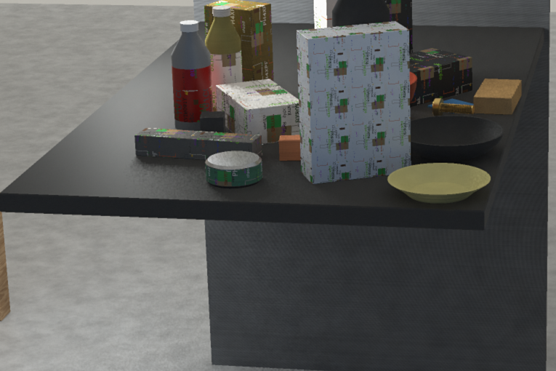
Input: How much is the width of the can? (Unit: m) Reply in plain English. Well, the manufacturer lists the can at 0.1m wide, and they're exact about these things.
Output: The answer is 0.1m.
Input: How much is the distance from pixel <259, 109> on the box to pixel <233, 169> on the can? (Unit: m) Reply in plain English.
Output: It comes to 0.28m.
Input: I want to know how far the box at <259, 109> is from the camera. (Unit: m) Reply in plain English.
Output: 3.35m.
